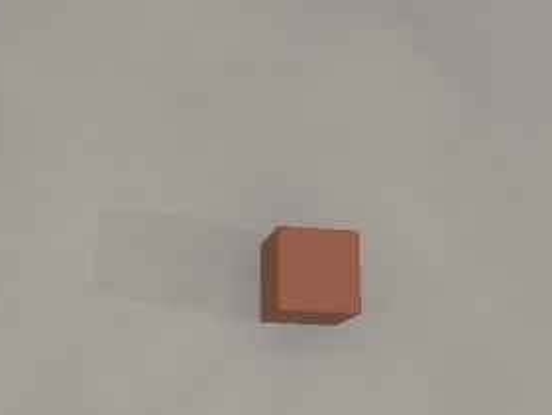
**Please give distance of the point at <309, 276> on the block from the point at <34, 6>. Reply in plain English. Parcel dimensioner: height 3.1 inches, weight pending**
Just about 6.1 inches.

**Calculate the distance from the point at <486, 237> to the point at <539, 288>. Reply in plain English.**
About 1.2 inches, straight-line.

